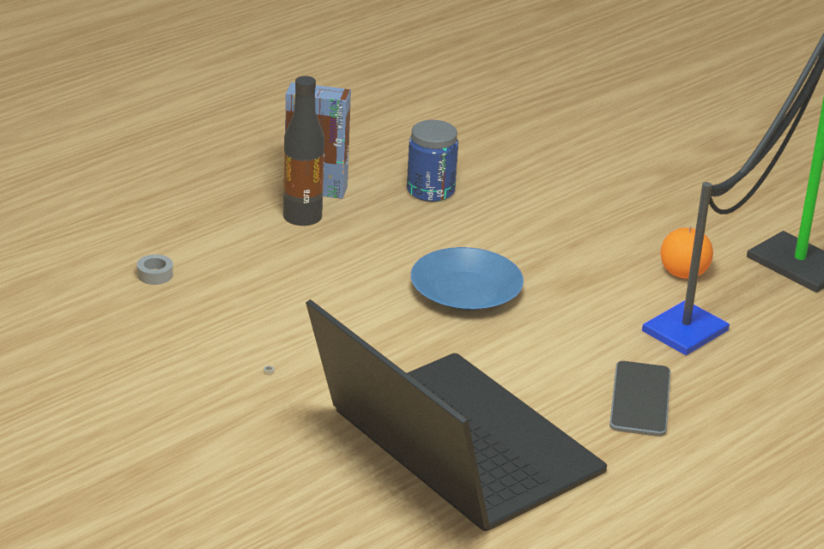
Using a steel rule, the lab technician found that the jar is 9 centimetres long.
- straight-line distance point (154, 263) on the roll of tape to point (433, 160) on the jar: 33 centimetres
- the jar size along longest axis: 9 centimetres
